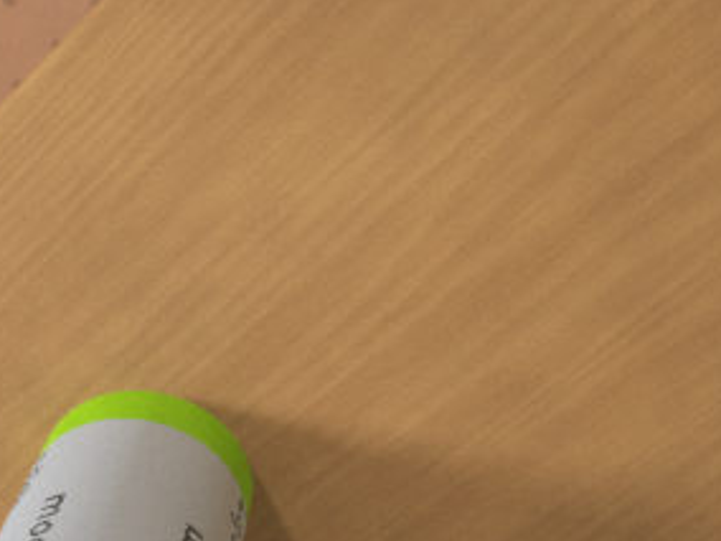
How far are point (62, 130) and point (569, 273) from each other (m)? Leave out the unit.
0.14
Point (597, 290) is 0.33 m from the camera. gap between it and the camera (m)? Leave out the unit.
0.33
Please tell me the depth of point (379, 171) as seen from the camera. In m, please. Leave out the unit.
0.318
